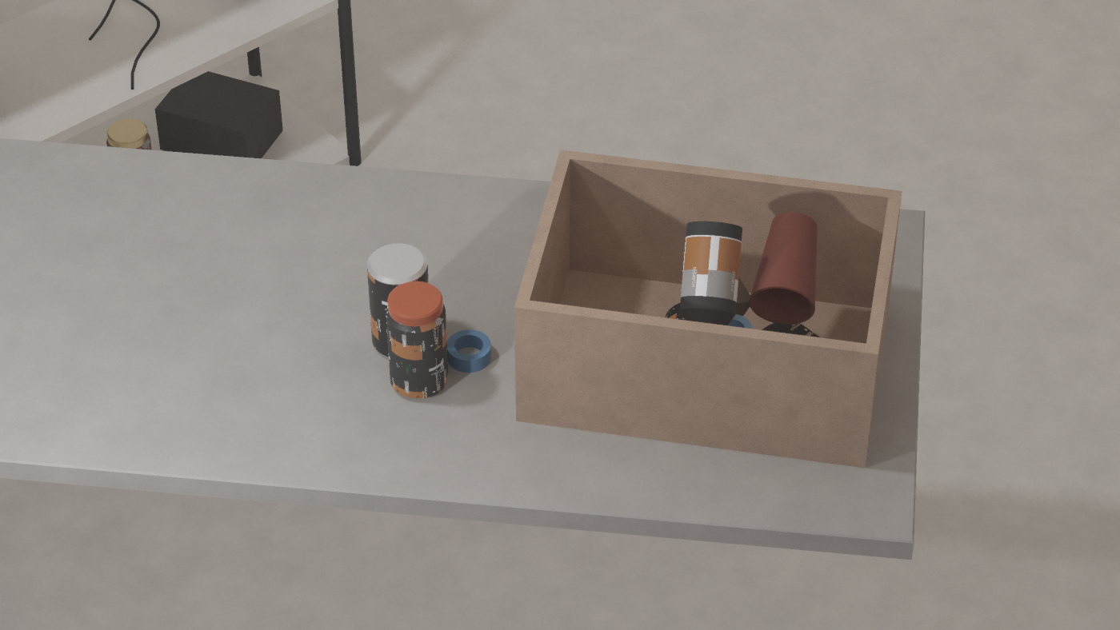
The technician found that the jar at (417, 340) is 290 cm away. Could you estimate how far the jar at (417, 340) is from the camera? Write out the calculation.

Depth = 290.0 cm (from the question)
No estimate is needed, so the answer is 290.0 cm.
